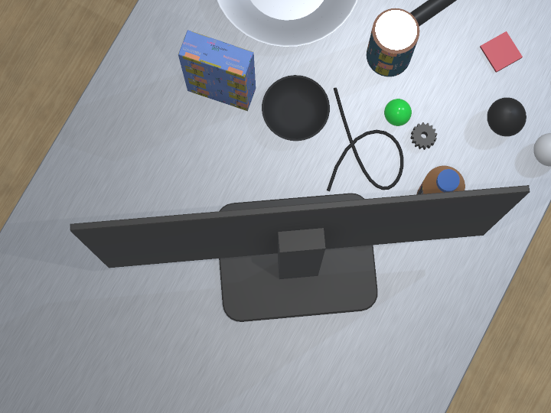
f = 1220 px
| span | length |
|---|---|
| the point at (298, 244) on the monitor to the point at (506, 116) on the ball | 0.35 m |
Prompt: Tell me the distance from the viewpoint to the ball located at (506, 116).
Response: 1.4 m

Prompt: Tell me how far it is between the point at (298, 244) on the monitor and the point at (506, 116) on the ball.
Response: 0.35 m

